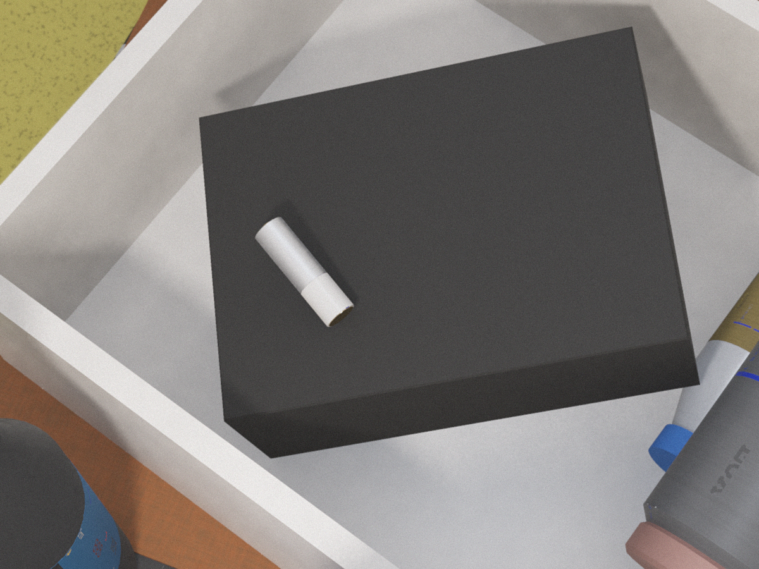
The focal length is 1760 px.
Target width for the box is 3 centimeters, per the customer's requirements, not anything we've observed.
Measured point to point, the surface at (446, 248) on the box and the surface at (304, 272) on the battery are 6.1 centimeters apart.
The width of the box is 19.7 centimeters.
